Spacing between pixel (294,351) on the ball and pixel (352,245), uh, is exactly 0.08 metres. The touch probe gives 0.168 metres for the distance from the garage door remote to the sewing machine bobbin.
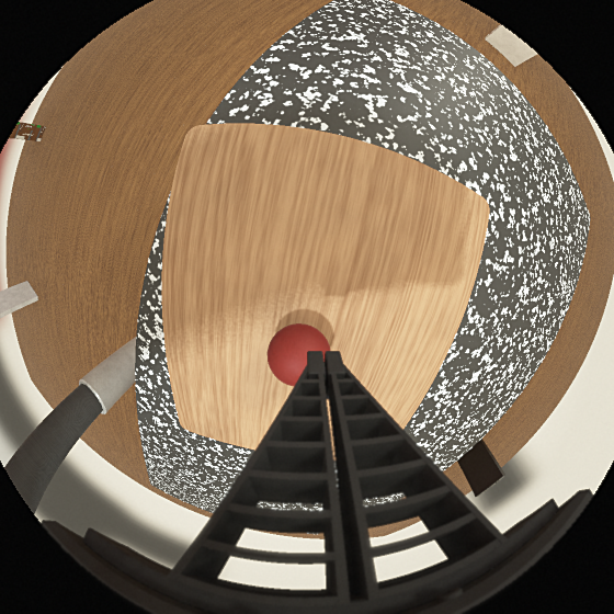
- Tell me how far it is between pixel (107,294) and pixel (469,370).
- I get 1.207 metres.
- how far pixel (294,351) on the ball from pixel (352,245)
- 0.08 metres, going by the figure you gave.
